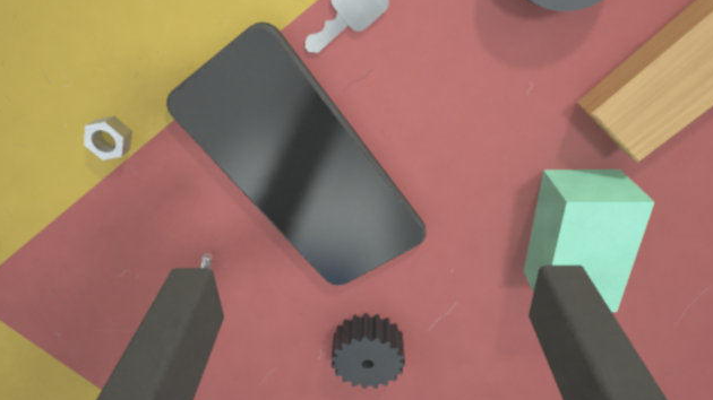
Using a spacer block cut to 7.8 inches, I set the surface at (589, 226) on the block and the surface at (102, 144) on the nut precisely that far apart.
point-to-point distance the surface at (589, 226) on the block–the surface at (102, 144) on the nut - 7.8 inches.
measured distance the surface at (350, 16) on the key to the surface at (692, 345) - 9.4 inches.
